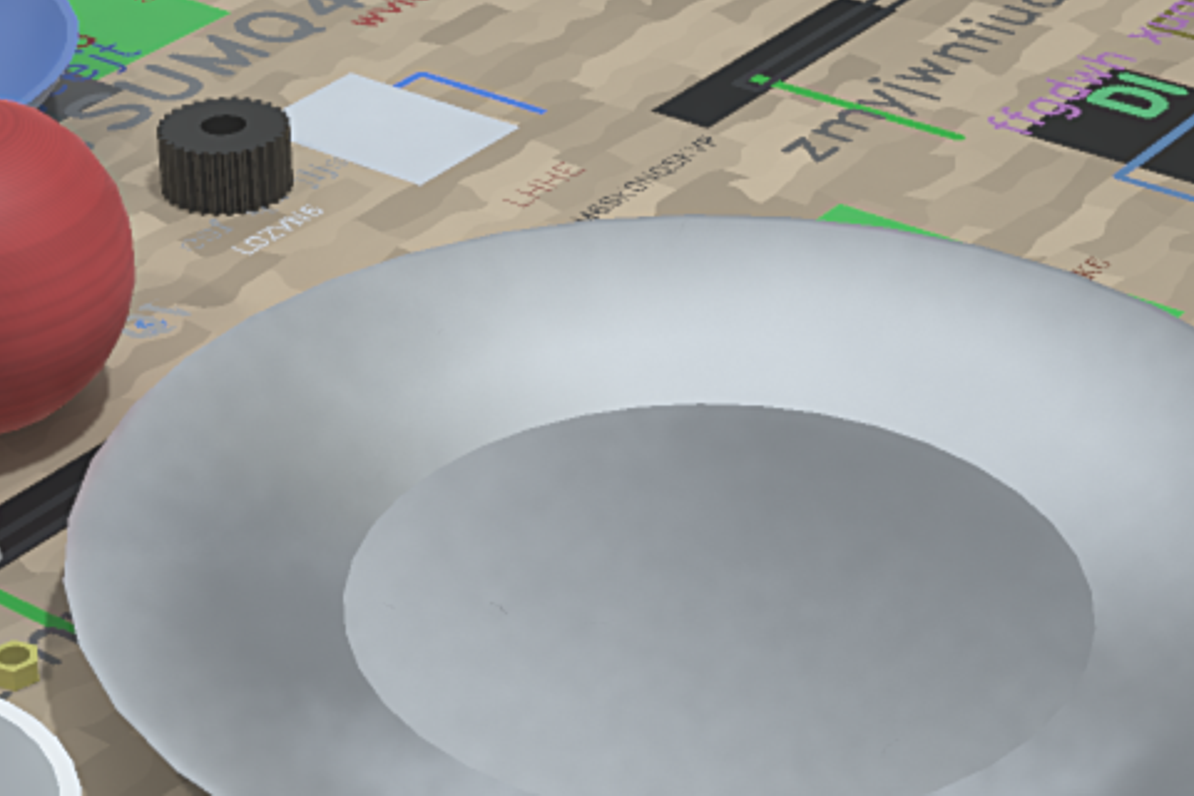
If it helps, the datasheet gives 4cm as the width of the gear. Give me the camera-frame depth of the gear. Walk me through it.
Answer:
Real span: about 4.0 cm (from the question)
Opposite edges: (160, 156), (289, 156)
Apparent span = 289 - 160 = 129 px
Focal length: about 3360 px
Distance from the camera = focal length * real span / apparent span = 3360 * 4.0 / 129 = 104.2 cm
